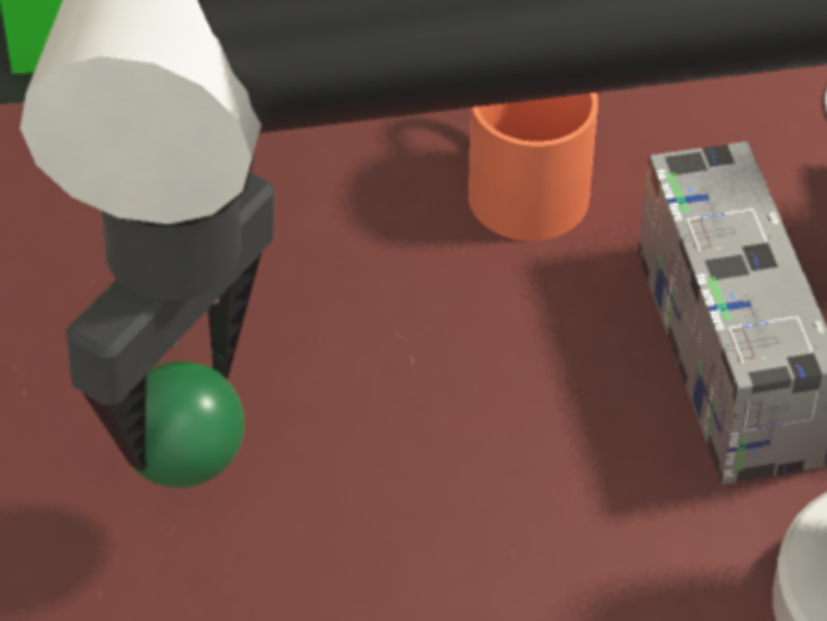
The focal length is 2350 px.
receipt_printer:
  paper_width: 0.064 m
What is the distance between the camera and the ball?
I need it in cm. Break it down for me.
Actual size ≈ 5.1 cm
Edges: (147, 418), (242, 437)
Size in pixels = √((242 - 147)² + (437 - 418)²) = 97 px
Distance = focal length × actual size / size in pixels = 2350 × 5.1 / 97 = 123.6 cm
